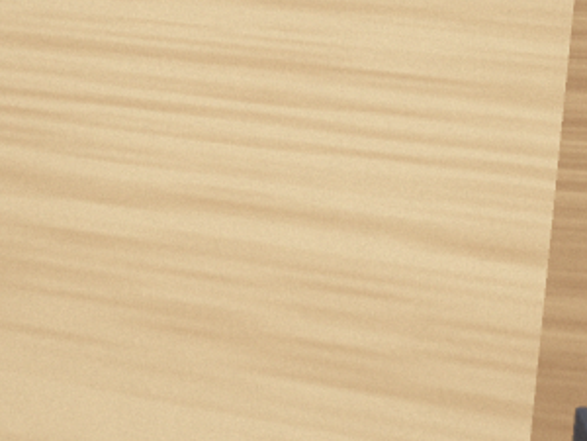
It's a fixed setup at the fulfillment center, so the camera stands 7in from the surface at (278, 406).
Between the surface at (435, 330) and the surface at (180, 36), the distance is 5in.
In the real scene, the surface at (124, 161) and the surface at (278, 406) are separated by 3in, point to point.
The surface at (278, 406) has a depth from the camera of 7in.
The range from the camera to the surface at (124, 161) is 9in.
